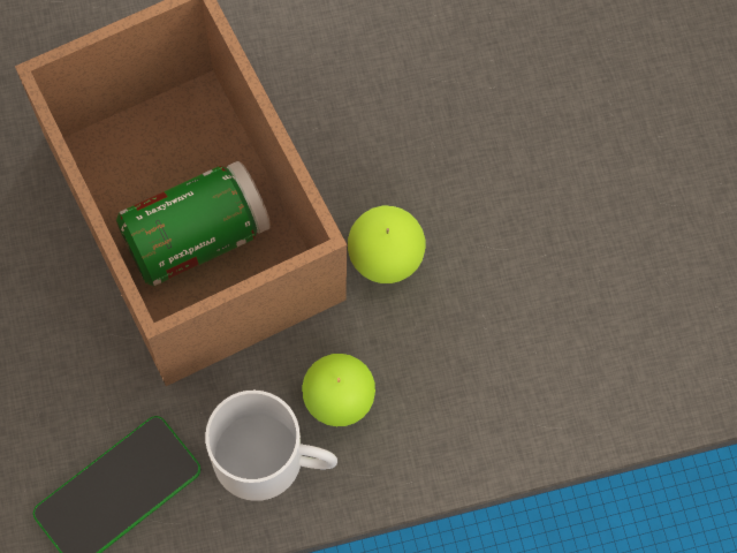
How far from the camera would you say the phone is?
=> 1.62 m
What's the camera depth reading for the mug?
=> 1.64 m
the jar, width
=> 0.08 m
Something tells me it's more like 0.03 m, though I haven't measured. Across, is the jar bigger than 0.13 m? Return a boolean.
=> false
